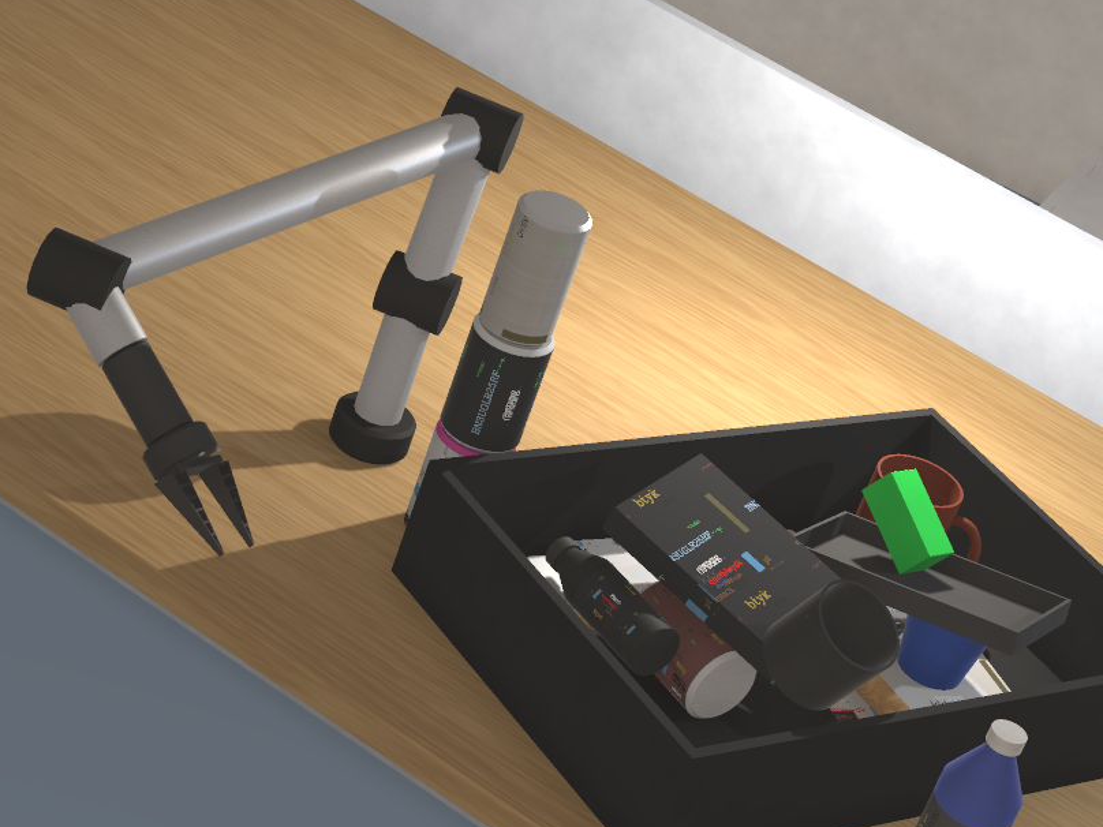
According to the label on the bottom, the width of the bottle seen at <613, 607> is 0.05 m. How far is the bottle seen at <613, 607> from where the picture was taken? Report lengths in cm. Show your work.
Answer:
Actual size ≈ 5.0 cm (given)
Edge pixels: (589, 623), (629, 584)
Size in the image = √((629 - 589)² + (623 - 584)²) = 56 px
Focal length ≈ 3150 px
Depth = focal length · actual size / size in the image = 3150 · 5.0 / 56 = 281.2 cm
